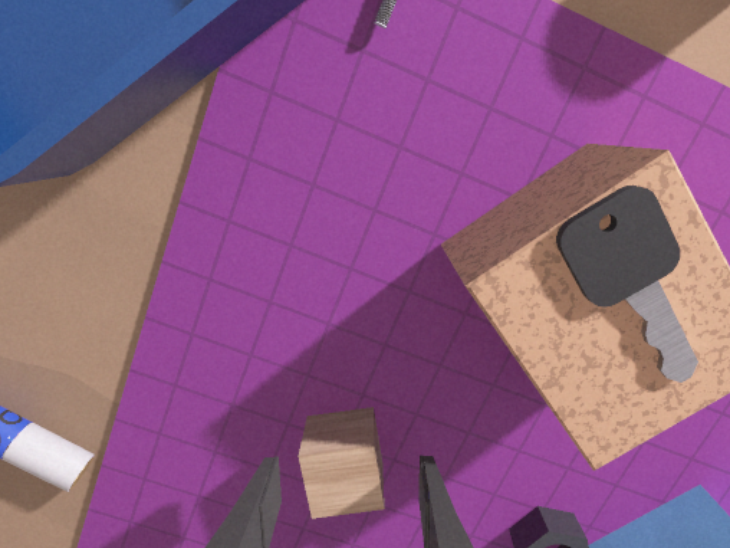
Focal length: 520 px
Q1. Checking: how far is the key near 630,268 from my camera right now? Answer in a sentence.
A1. The distance from the camera to the key near 630,268 is 119 millimeters.

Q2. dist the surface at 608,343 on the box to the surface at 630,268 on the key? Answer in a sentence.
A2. Between the surface at 608,343 on the box and the surface at 630,268 on the key, the distance is 20 millimeters.

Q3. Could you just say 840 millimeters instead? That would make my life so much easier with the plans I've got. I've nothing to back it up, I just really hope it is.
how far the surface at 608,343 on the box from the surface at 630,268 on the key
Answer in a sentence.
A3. A straight line from the surface at 608,343 on the box to the surface at 630,268 on the key would be 20 millimeters long.

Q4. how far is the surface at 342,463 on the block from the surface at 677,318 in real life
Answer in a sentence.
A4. The vector from the surface at 342,463 on the block to the surface at 677,318 has a length of 104 millimeters.

